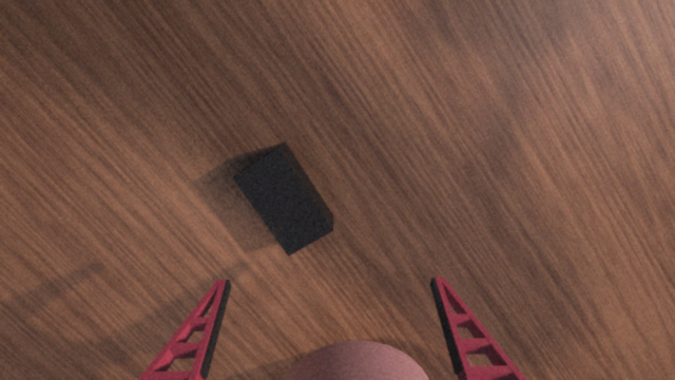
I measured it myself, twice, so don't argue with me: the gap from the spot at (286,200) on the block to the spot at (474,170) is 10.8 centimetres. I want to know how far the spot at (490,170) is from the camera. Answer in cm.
19.5

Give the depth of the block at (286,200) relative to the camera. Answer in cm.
17.5

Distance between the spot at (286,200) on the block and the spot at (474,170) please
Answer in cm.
10.8

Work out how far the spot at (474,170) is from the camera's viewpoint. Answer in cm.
19.5

